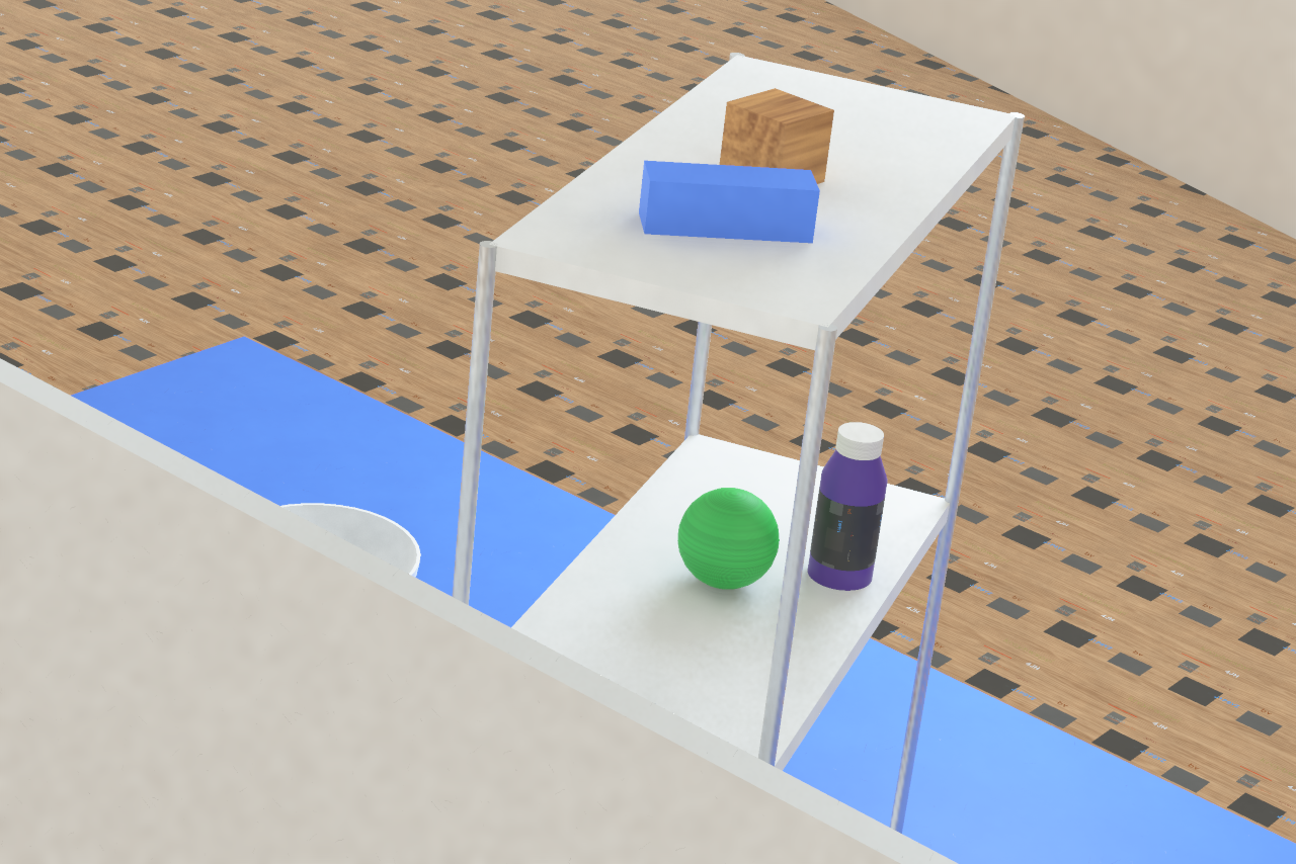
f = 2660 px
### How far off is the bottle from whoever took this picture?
1.74 m

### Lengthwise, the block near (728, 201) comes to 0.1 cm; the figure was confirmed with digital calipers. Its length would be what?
That 0.1 cm doesn't fit this picture. I'd estimate 0.1 m.

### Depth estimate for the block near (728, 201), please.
1.51 m

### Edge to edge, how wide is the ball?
0.07 m

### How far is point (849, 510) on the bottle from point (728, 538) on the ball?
0.09 m

